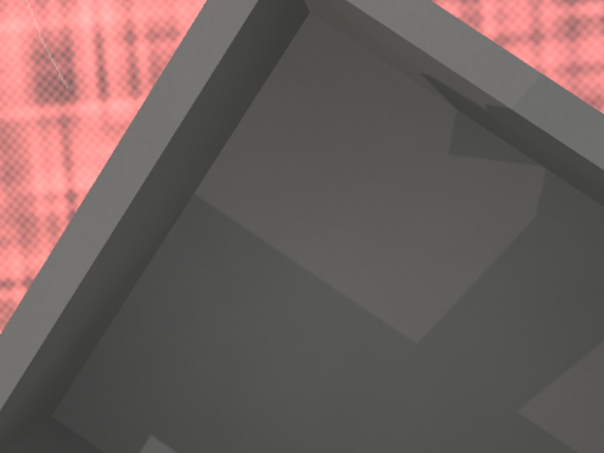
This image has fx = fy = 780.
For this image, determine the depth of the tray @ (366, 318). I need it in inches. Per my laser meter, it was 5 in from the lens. 5 in
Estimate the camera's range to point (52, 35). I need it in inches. 5.2 in
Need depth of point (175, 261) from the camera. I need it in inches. 5.1 in
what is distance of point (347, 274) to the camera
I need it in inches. 5 in
